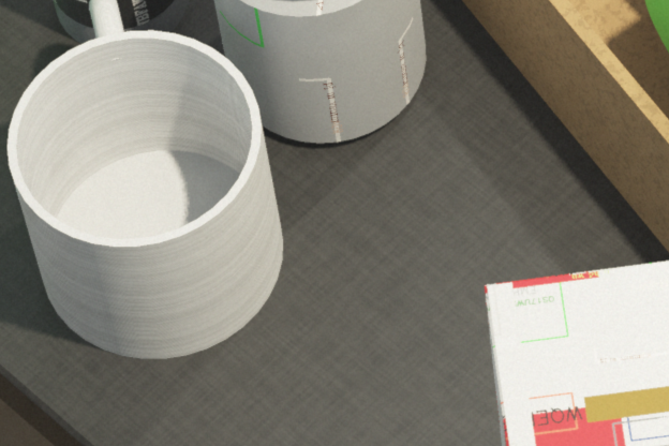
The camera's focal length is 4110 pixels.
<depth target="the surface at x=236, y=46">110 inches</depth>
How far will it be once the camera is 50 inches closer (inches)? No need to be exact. 60 inches
